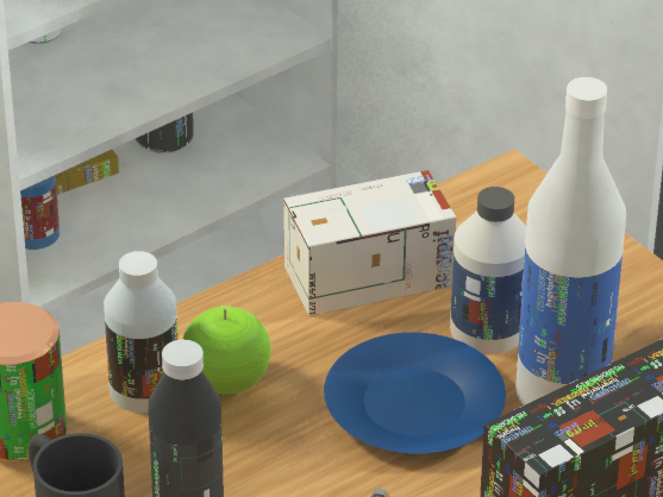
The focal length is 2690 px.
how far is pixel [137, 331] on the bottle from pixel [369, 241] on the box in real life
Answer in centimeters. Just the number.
23
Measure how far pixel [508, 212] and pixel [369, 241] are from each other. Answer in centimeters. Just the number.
13
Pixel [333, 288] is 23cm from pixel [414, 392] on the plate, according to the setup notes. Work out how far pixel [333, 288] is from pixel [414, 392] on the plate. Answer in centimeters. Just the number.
23
